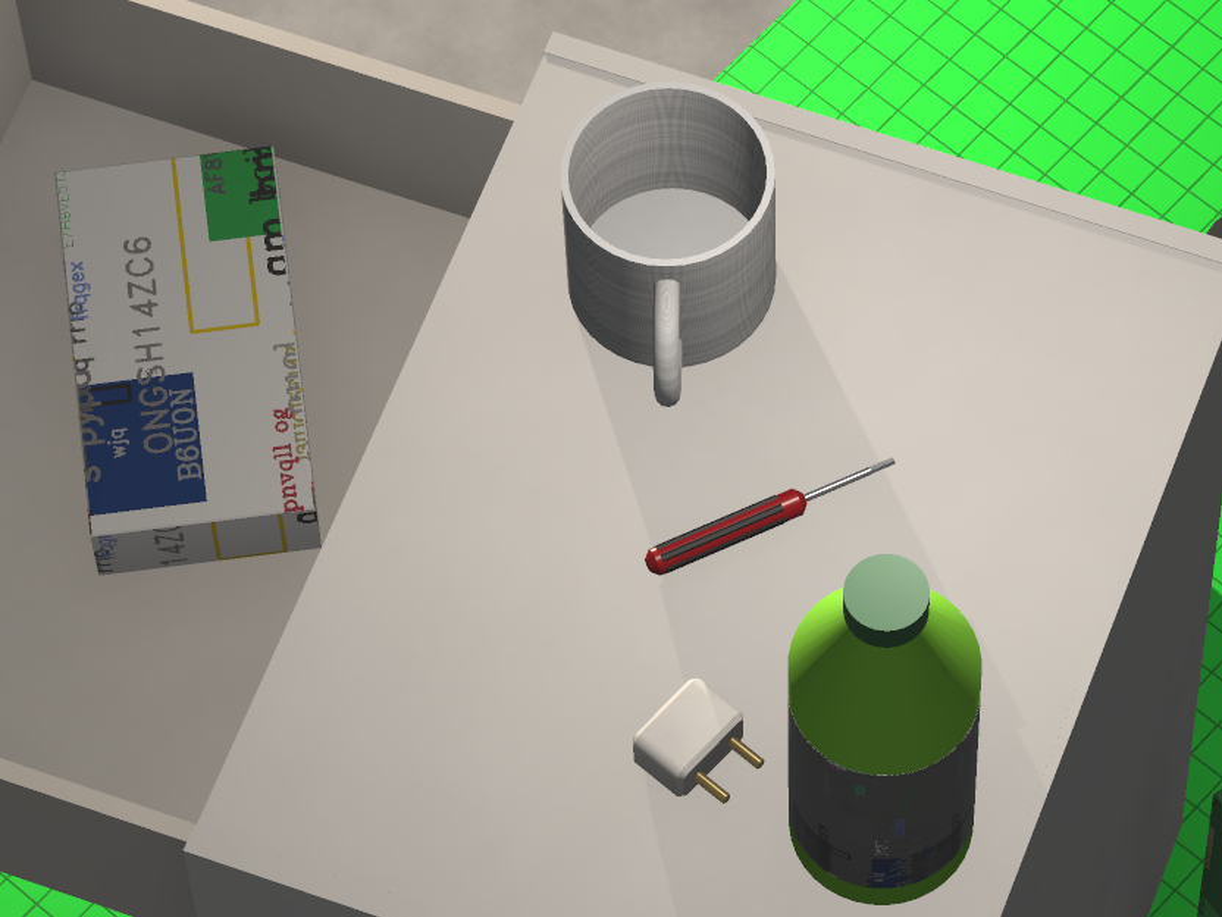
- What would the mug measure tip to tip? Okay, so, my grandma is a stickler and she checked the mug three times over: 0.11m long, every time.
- 0.11m
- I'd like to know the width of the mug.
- about 0.08m
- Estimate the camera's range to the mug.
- about 2.41m
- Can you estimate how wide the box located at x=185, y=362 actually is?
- about 0.09m
